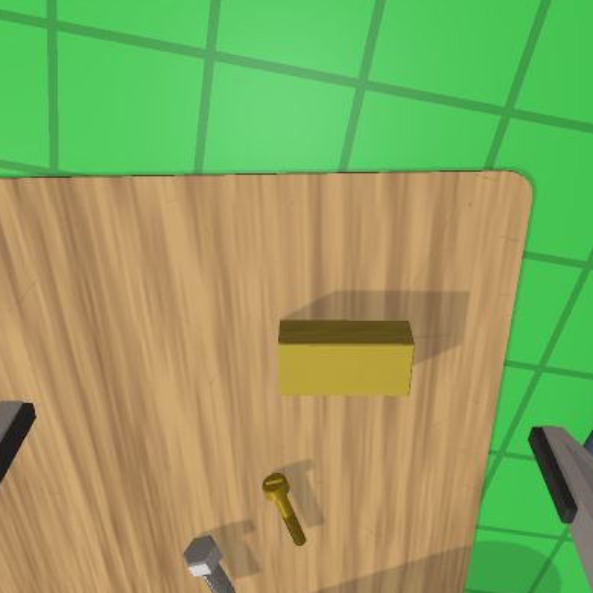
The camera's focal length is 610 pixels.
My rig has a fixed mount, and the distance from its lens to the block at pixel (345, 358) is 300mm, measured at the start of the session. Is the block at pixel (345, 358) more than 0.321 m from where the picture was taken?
No
